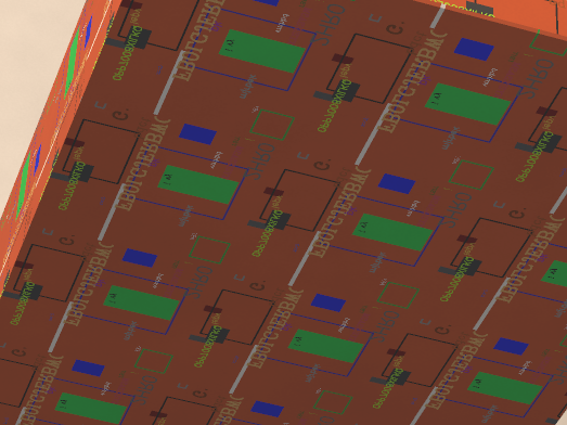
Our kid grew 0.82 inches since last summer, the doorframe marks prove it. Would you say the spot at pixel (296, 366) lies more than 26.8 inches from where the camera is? yes
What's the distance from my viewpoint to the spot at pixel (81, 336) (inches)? About 31.8 inches.
